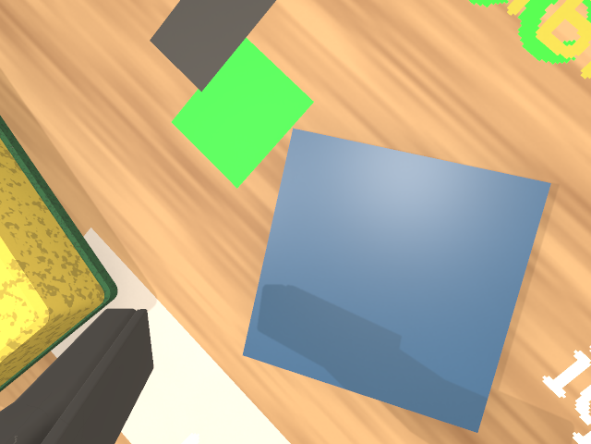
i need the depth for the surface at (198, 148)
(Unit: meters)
About 0.145 meters
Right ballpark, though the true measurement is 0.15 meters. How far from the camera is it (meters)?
0.15 meters
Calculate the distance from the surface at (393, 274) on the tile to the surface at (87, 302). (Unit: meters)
About 0.093 meters
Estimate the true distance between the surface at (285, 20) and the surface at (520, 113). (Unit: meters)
About 0.072 meters
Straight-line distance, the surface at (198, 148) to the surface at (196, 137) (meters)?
About 0.004 meters
